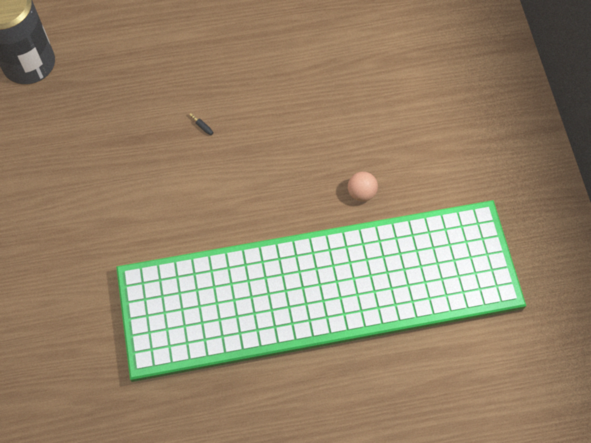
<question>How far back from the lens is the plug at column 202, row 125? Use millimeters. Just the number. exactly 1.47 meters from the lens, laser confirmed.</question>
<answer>1470</answer>
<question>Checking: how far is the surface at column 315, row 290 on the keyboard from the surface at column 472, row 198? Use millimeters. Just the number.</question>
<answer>299</answer>
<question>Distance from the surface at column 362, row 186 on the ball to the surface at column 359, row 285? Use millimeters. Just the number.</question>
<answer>155</answer>
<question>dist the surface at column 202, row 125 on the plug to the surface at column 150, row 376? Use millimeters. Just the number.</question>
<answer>420</answer>
